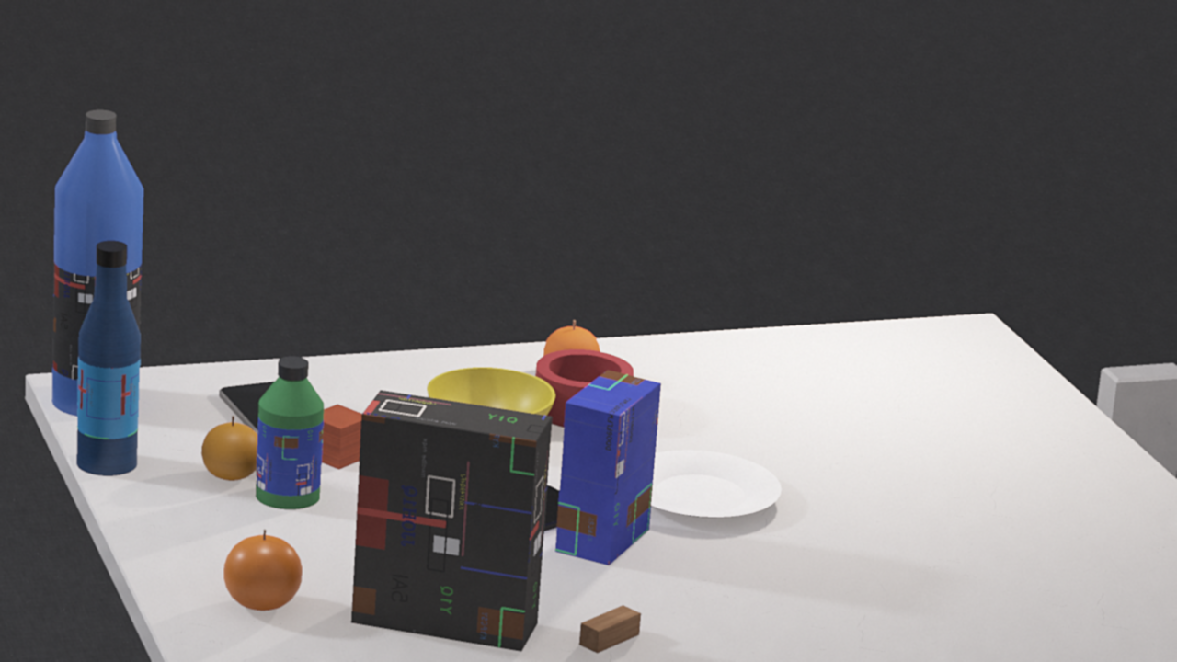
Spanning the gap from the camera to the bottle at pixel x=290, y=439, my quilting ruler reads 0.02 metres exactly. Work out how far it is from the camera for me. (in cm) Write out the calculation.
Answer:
0.02 metres can't be right, so I'll go by the picture.
Physical size ≈ 6.2 cm
Endpoints: (257, 431), (322, 434)
Apparent size = √((322 - 257)² + (434 - 431)²) = 65 px
Focal length ≈ 3740 px
Distance = focal length × physical size / apparent size = 3740 × 6.2 / 65 = 356.7 cm
